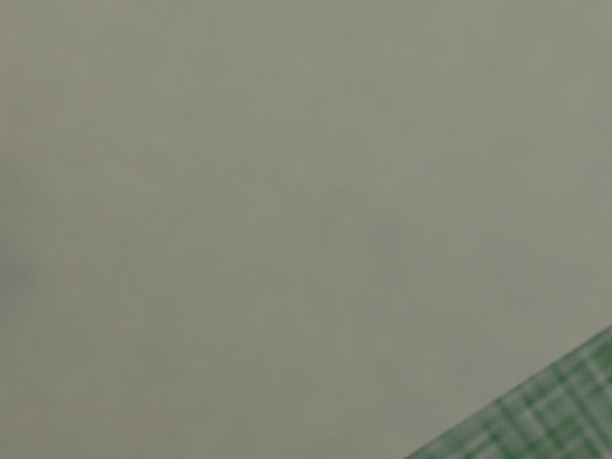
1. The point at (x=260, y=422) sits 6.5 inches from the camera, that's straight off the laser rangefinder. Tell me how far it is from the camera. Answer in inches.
Based on your figure, 6.5 inches.
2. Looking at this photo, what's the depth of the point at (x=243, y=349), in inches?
Depth: 6.4 inches.
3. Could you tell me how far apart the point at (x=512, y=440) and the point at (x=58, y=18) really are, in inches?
Straight line: 3.5 inches.
